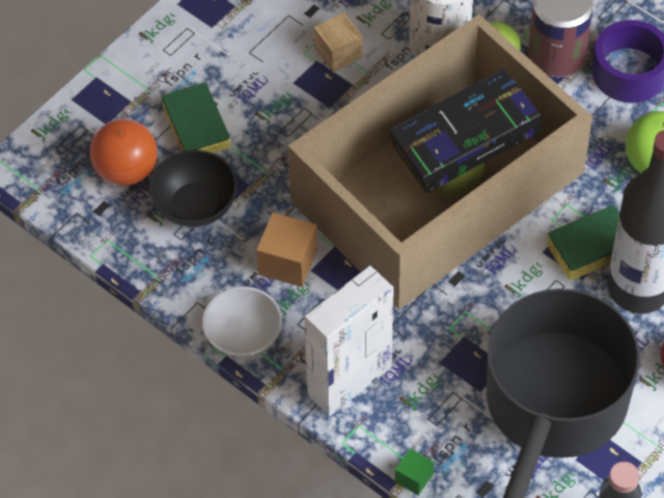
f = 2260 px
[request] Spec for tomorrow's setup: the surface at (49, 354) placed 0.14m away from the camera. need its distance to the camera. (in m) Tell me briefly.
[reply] Somewhere near 3.51m.
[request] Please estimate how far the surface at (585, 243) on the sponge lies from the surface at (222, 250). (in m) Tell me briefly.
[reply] I'd say 0.43m.
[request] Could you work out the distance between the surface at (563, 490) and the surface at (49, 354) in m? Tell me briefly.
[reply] ~1.2m
